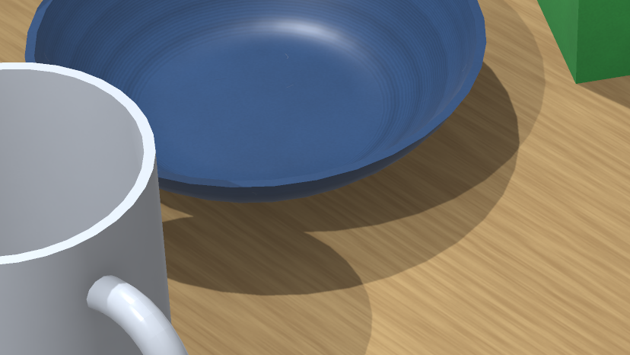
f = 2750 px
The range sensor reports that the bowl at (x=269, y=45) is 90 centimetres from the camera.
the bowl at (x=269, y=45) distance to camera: 90 centimetres
